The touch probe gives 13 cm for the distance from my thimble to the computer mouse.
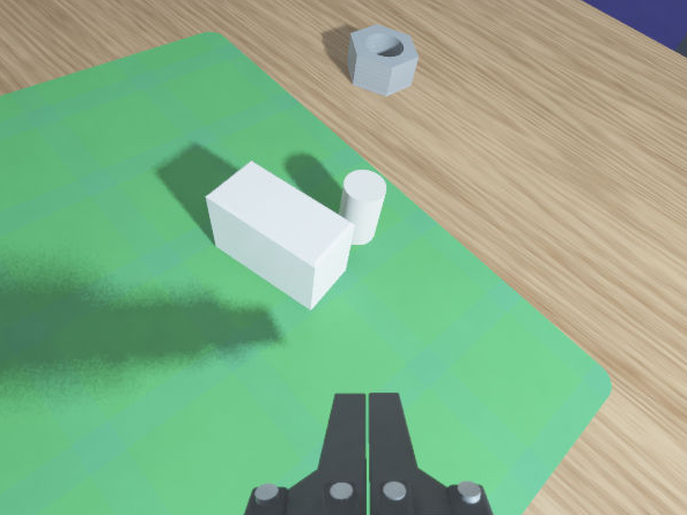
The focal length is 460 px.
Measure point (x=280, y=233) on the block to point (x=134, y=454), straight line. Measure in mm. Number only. 92
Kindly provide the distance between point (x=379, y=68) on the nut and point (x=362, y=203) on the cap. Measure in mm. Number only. 120
